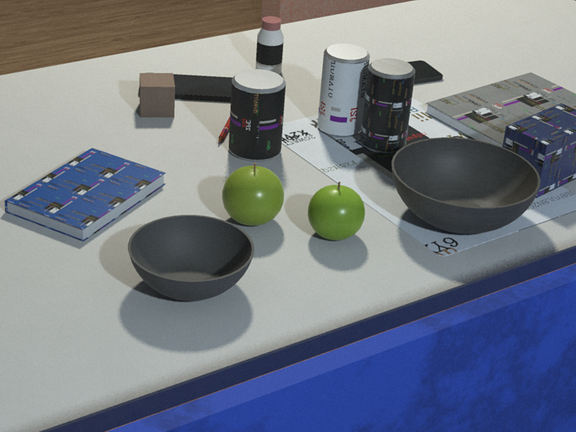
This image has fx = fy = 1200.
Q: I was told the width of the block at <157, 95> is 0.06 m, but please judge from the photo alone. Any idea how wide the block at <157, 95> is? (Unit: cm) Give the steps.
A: Distance ≈ 174.3 cm
Edge pixels: (139, 95), (174, 95)
Size in pixels = 174 - 139 = 35 px
True size = distance · size in pixels / focal length = 174.3 · 35 / 1200 = 5.1 cm
